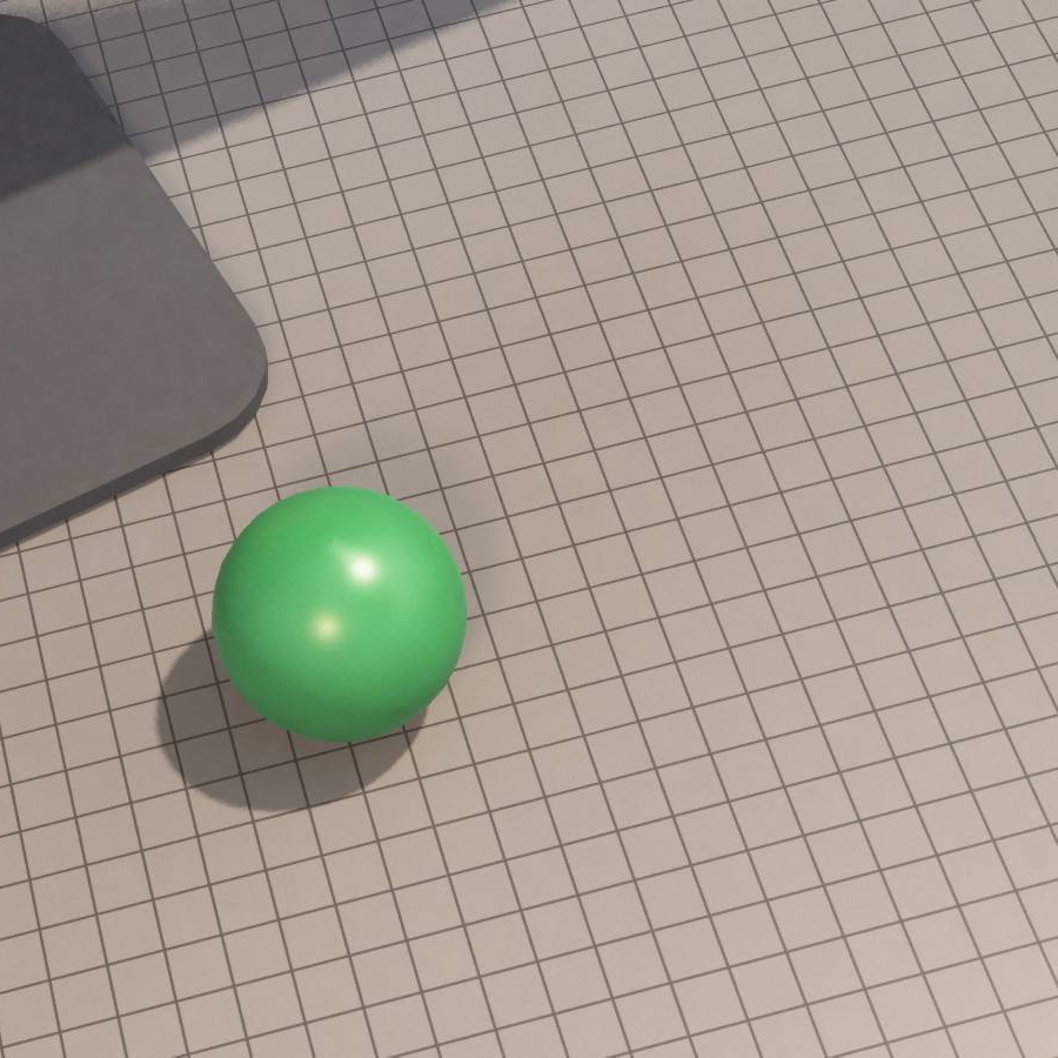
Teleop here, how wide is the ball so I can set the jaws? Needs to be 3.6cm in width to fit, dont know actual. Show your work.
Distance from the camera ≈ 59.9 cm
Edge pixels: (212, 613), (466, 613)
Size in pixels = 466 − 212 = 254 px
Focal length ≈ 2750 px
Actual size = distance from the camera × size in pixels ÷ focal length = 59.9 × 254 ÷ 2750 = 5.5 cm
